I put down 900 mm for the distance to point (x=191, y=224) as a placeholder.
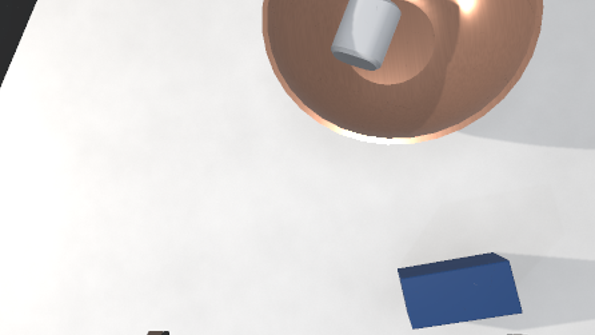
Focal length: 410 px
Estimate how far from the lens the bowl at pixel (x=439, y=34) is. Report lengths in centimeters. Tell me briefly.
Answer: Its depth is about 25cm.
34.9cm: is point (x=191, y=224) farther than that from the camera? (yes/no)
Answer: no
